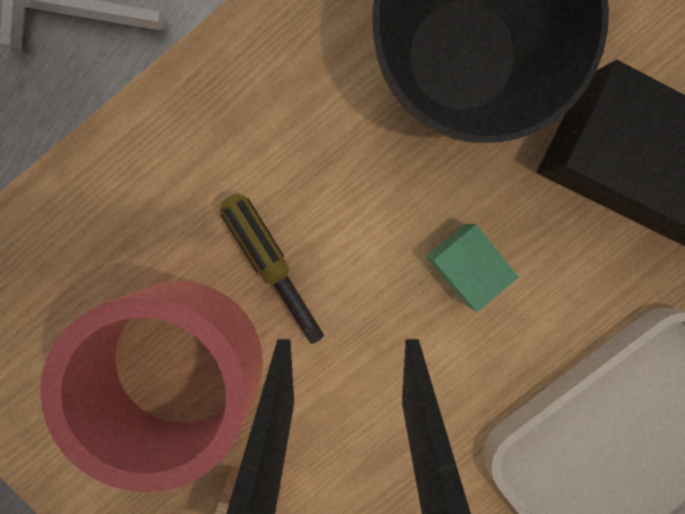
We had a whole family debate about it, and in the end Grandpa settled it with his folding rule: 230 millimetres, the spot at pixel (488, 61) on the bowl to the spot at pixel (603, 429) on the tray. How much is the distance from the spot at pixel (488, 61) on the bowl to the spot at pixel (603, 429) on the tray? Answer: 230 millimetres
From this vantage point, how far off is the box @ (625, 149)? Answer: 205 millimetres
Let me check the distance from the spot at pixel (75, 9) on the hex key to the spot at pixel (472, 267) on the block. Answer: 250 millimetres
